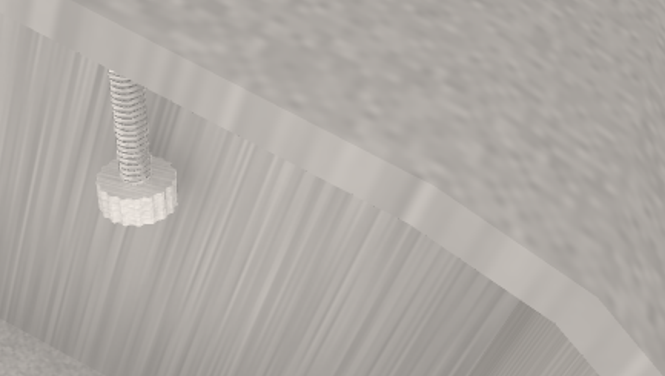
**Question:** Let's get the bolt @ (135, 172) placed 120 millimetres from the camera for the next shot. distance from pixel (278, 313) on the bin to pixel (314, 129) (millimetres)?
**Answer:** 131 millimetres or so.

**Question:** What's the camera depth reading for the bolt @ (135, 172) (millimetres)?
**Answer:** Around 151 millimetres.

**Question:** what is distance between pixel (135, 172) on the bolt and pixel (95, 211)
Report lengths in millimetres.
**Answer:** Looks like 22 millimetres.

